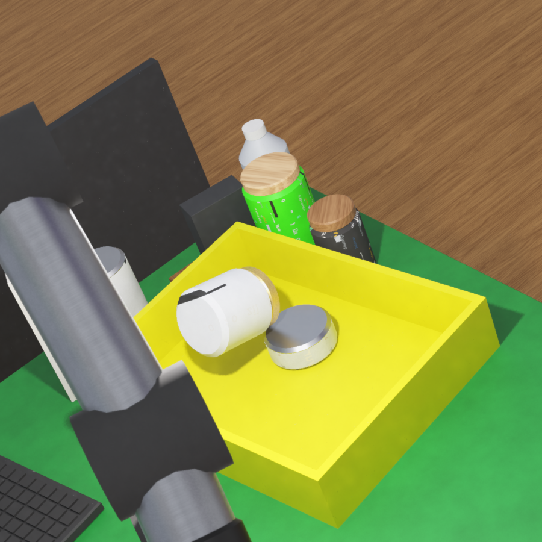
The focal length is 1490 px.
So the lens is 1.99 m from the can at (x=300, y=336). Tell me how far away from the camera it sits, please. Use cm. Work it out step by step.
Depth = 199.0 cm (your figure)
There's nothing to calculate: the depth is 199.0 cm.
